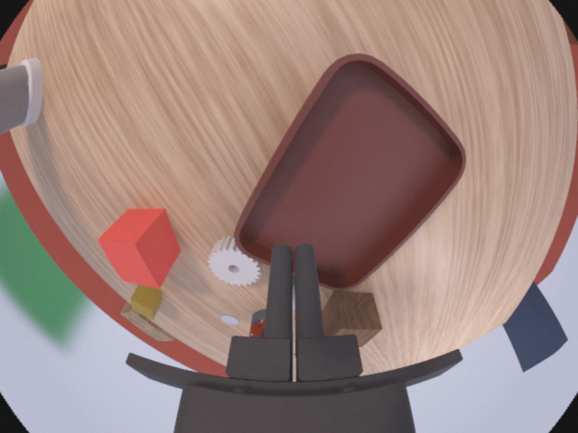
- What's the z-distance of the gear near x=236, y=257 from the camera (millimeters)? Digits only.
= 171
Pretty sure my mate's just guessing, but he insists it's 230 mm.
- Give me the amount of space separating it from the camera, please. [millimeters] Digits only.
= 171
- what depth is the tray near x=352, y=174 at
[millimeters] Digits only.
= 142
